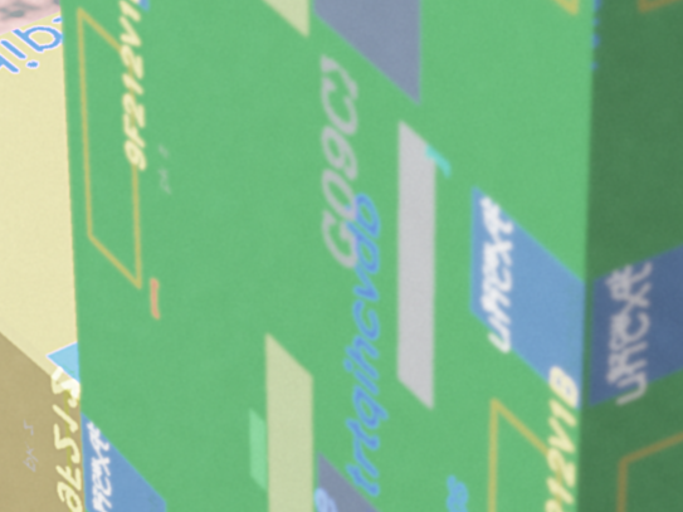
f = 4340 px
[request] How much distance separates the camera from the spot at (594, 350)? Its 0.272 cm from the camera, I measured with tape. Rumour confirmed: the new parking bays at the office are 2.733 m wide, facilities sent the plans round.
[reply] Roughly 0.272 m. The 0.272 cm figure must have the wrong number or unit.
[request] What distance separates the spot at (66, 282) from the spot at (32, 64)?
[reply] Just about 0.038 m.
